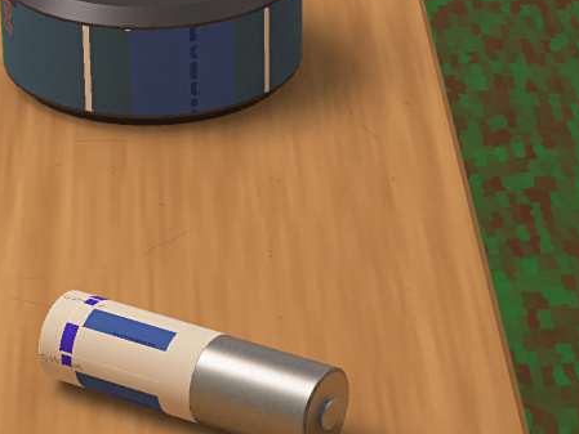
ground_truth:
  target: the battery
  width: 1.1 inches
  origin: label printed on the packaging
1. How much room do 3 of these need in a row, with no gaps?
3.3 inches
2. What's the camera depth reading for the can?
40.9 inches
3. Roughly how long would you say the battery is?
4 inches
